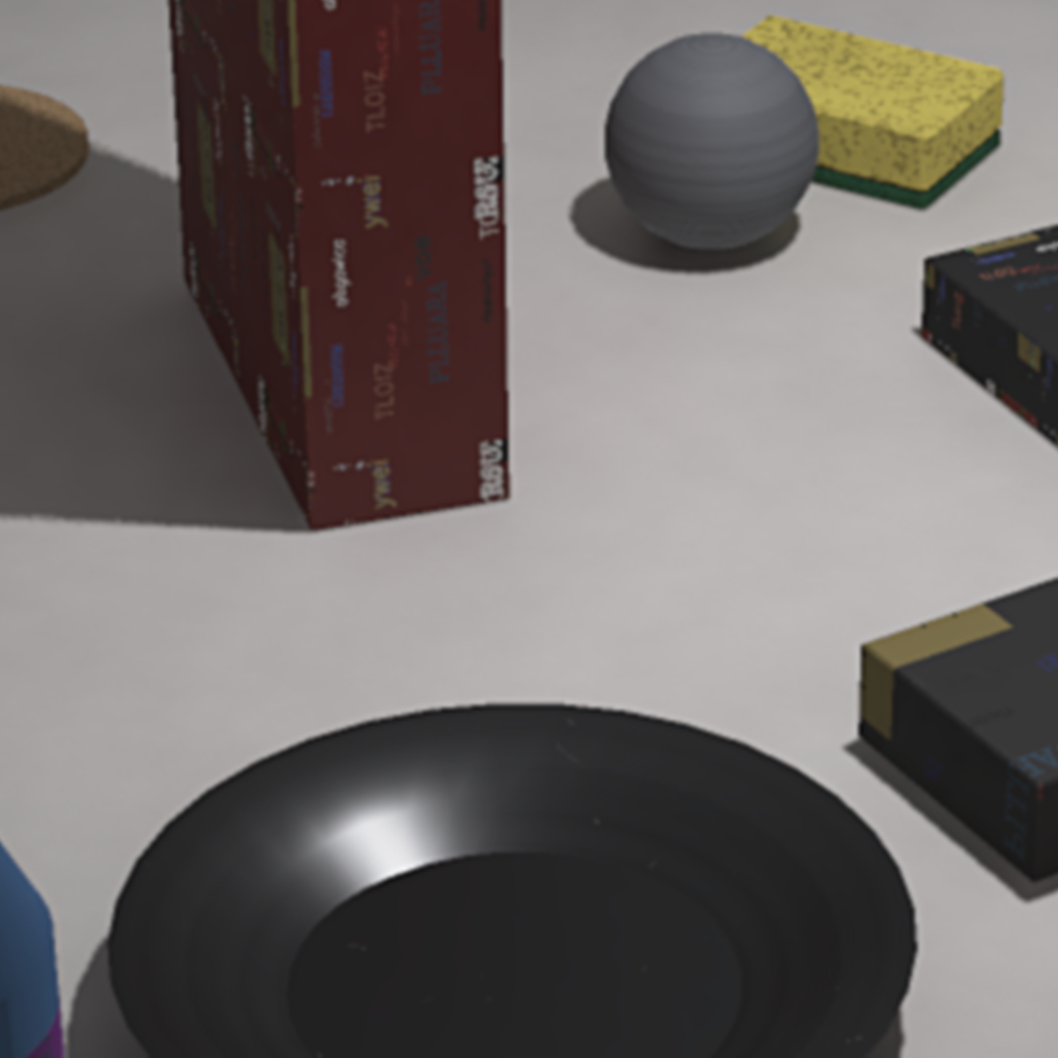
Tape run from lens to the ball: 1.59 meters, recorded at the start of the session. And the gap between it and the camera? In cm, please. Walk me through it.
Distance ≈ 159.0 cm (your figure)
Answer: 159.0 cm
